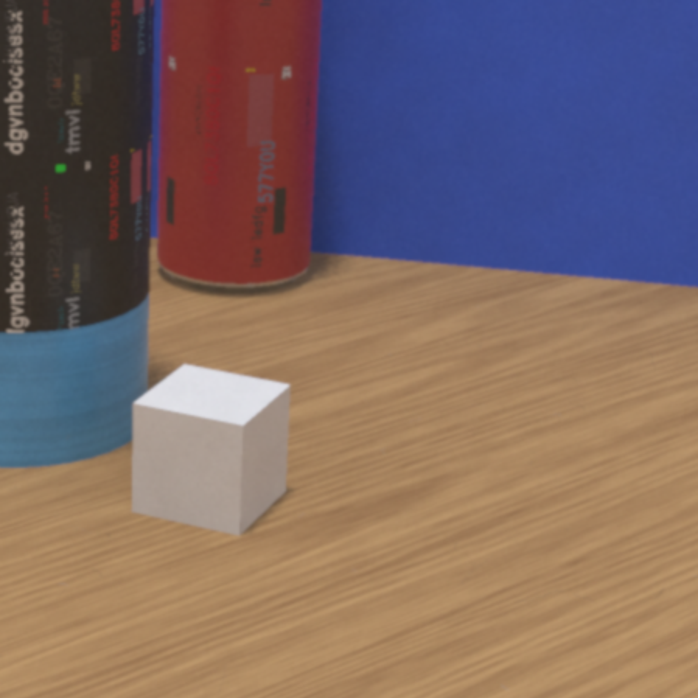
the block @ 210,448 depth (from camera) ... 0.57 meters
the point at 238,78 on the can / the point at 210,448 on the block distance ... 0.19 meters
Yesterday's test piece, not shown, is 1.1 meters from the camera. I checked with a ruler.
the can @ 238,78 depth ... 0.72 meters
